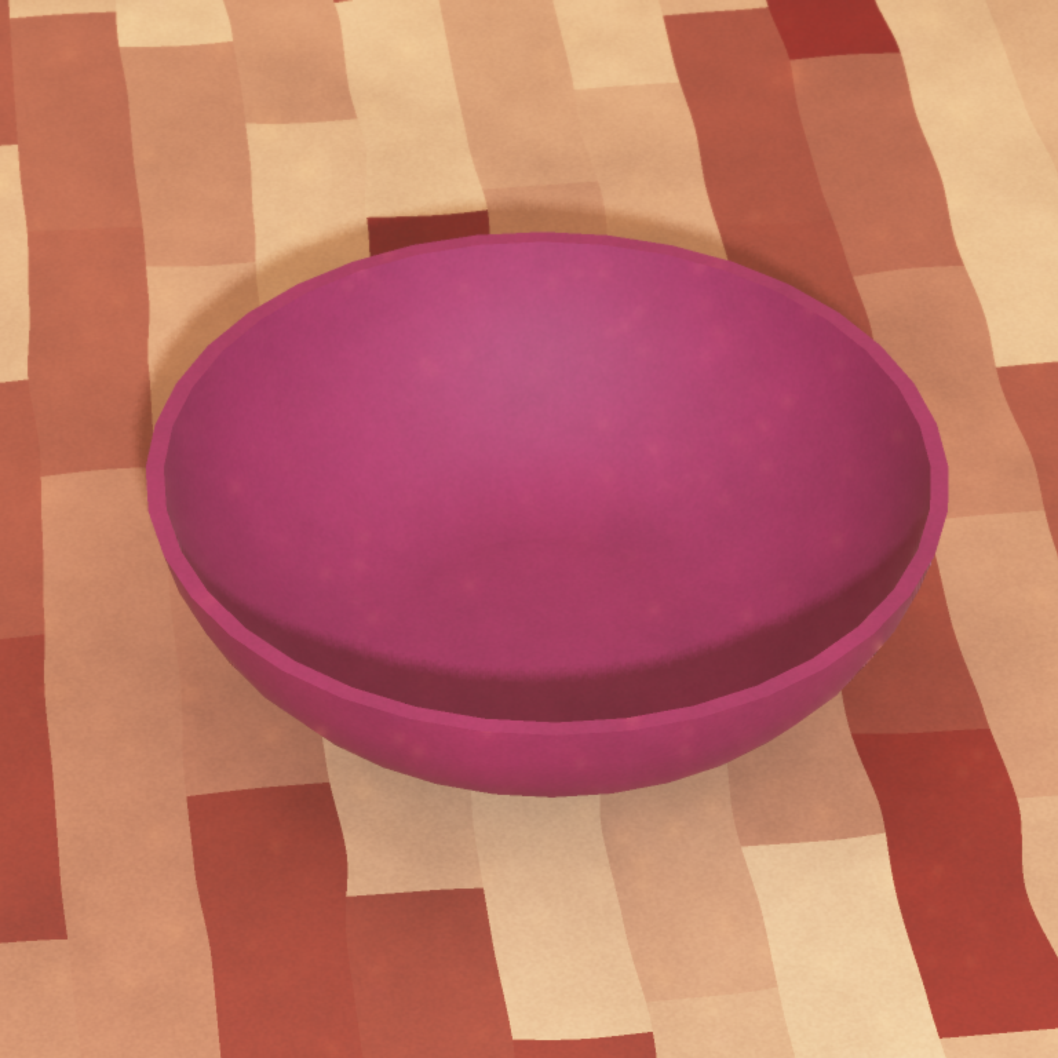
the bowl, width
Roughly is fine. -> 0.13 meters.
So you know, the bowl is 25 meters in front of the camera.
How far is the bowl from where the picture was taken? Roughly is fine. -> It looks closer to 0.85 meters, so I'd double-check that 25 meters.
